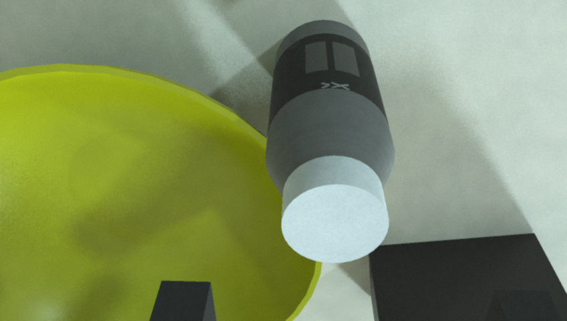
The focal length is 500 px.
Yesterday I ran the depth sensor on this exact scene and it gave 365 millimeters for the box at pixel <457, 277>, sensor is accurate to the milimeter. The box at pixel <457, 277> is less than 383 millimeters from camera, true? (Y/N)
Y
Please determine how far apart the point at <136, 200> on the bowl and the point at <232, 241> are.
79 millimeters
